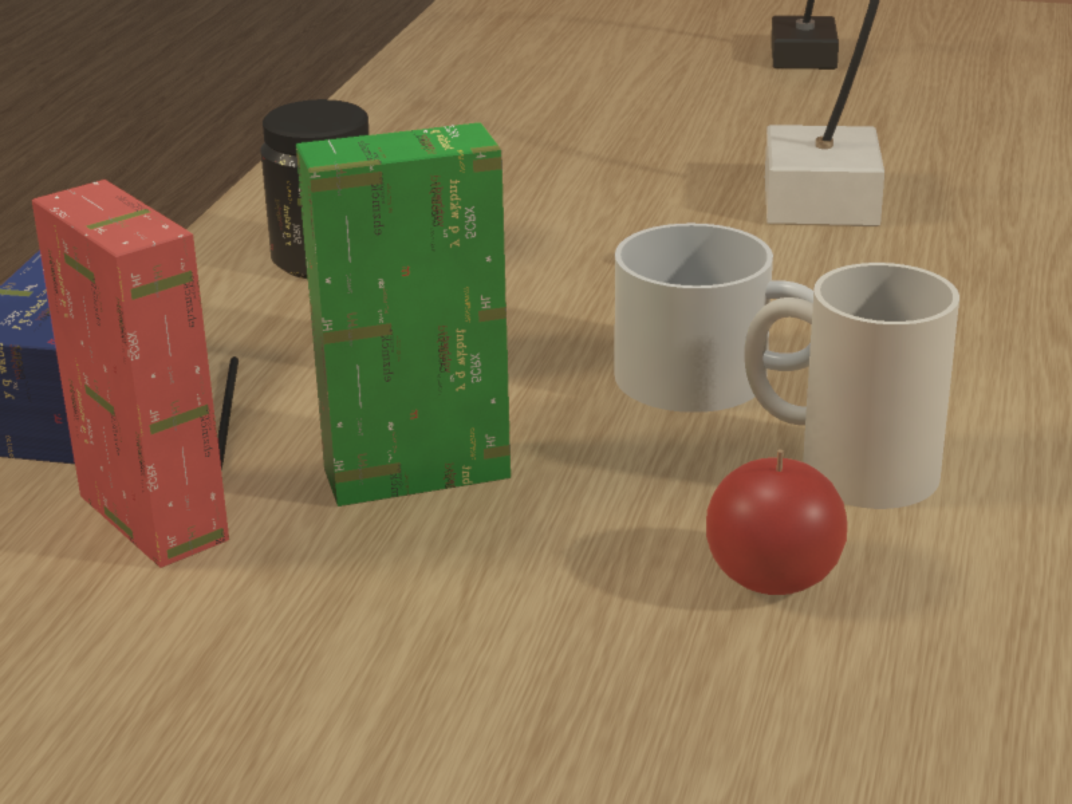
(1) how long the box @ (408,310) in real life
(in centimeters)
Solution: 18.5
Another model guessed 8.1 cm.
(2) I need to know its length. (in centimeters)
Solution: 18.5
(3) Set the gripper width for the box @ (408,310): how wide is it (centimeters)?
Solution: 9.5
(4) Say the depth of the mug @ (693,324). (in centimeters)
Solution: 96.4
